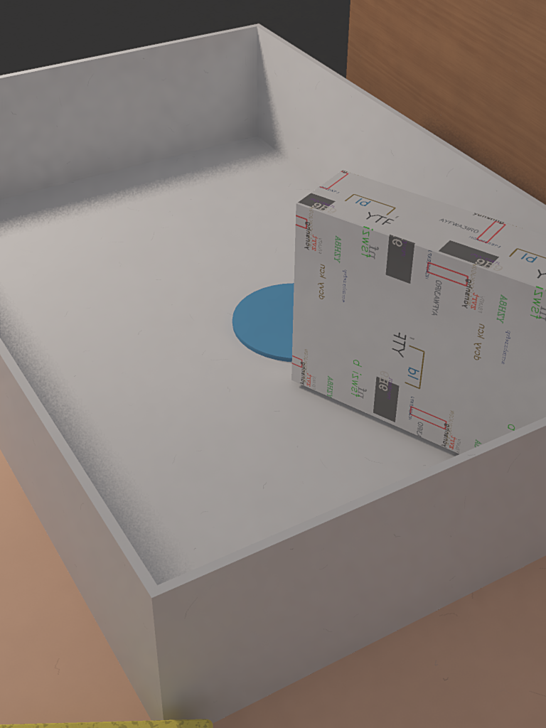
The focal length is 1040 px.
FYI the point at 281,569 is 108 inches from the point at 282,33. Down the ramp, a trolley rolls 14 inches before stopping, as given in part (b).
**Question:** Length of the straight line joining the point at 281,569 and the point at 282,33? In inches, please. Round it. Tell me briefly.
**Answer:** From what you told me, 108 inches.

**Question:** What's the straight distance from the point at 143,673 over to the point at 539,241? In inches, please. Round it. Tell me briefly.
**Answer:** 13 inches

